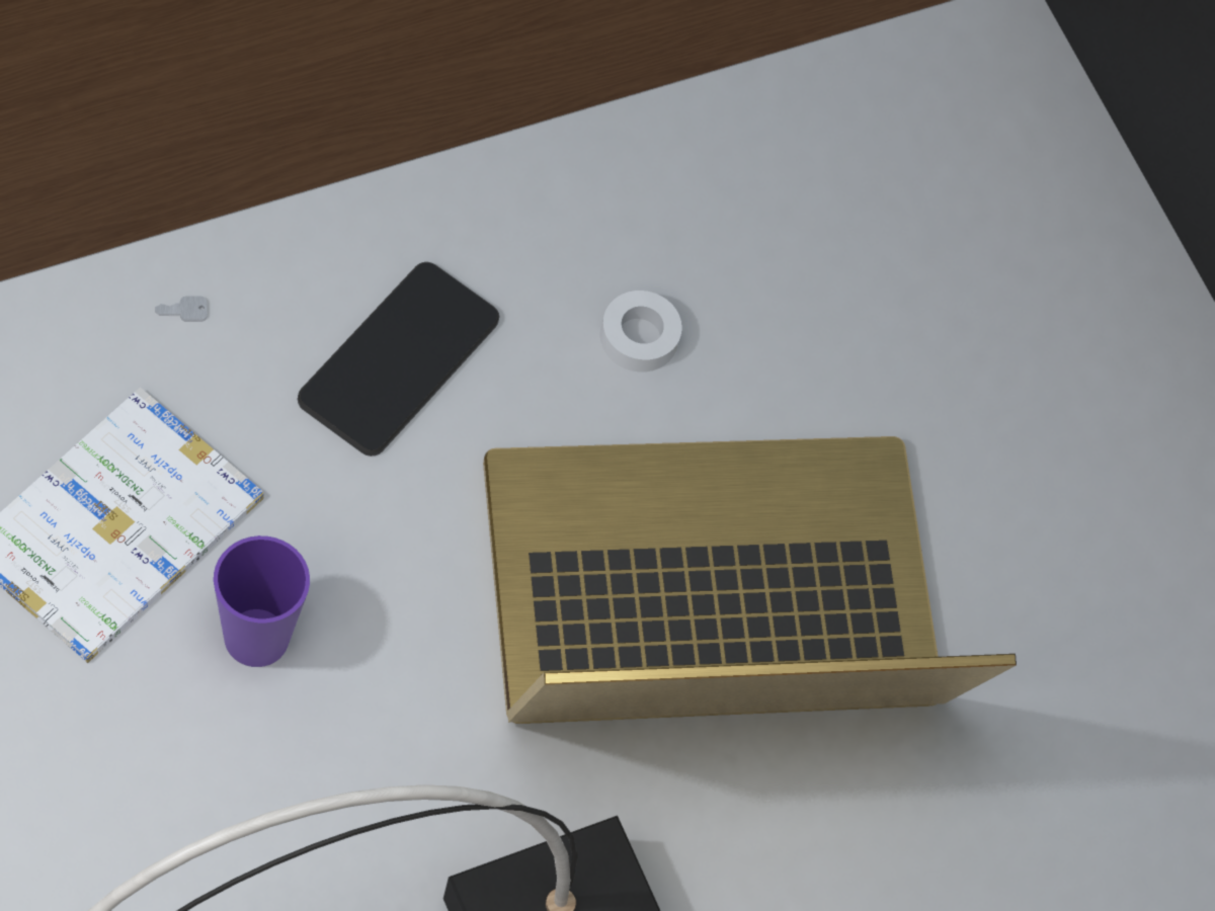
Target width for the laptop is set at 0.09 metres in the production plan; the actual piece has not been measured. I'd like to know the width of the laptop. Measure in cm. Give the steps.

Depth: about 242.6 cm
Opposite edges: (494, 586), (923, 568)
Apparent size = sqrt((923 - 494)^2 + (586 - 568)^2) = 429 px
Focal length: about 3380 px
Actual size = depth * apparent size / focal length = 242.6 * 429 / 3380 = 30.8 cm
